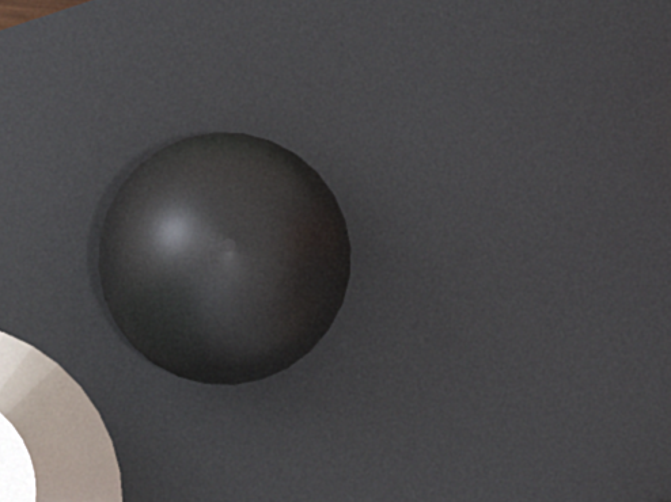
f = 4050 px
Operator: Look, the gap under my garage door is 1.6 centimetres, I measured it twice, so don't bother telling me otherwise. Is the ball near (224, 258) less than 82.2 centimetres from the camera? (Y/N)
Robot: Y
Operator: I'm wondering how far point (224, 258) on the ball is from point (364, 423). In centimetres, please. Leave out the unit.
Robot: 5.6
